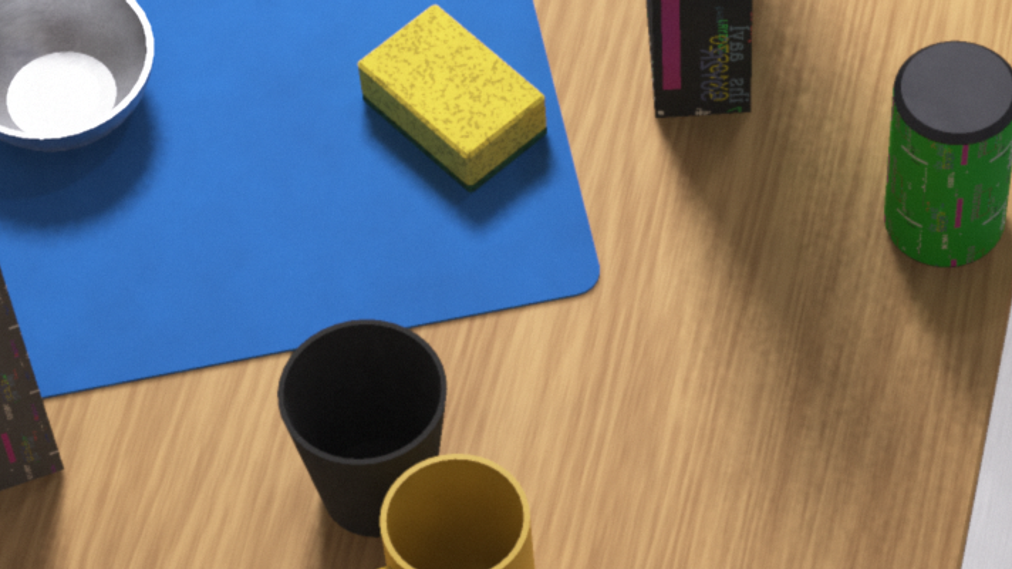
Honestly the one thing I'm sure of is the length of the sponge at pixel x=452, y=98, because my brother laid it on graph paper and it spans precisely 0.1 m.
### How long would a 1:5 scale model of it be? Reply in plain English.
Going by the figure you gave, it's 0.02 m.

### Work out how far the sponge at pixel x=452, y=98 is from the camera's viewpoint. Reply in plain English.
The sponge at pixel x=452, y=98 is at a depth of 1.98 m.

